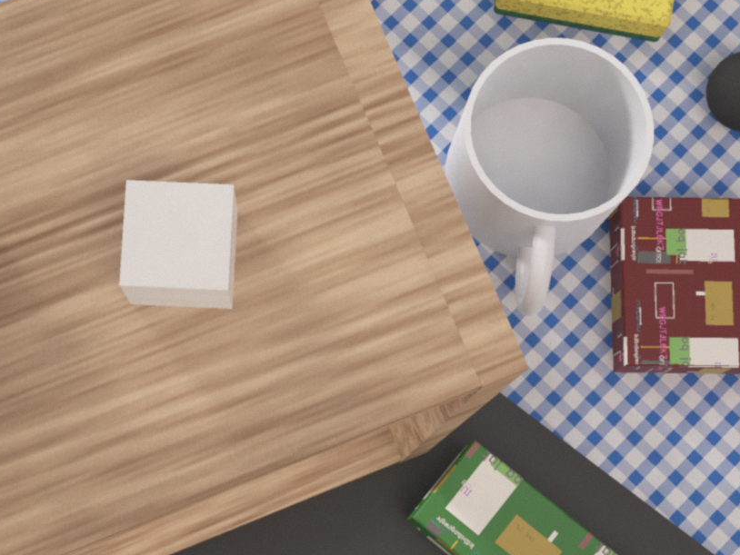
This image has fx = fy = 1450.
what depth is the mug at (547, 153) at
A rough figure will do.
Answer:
Around 73 centimetres
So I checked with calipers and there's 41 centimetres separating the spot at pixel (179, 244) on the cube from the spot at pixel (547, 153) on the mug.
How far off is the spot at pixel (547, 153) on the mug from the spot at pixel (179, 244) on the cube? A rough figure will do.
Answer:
41 centimetres
